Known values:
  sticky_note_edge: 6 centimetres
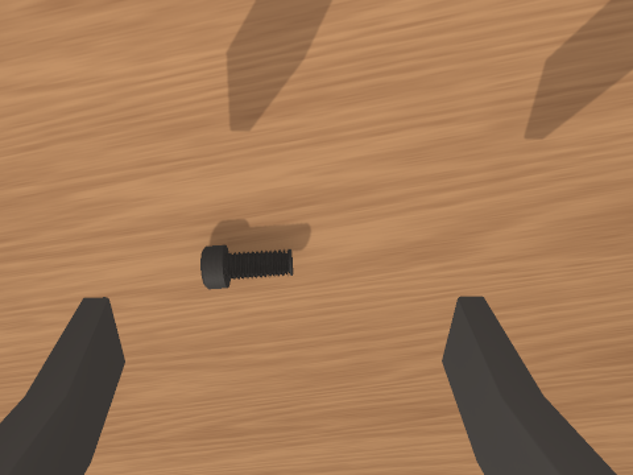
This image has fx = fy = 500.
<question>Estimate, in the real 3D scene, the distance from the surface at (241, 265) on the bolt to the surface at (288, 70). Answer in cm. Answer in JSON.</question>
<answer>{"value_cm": 6.7}</answer>
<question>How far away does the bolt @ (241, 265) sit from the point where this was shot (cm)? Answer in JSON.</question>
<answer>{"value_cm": 17.3}</answer>
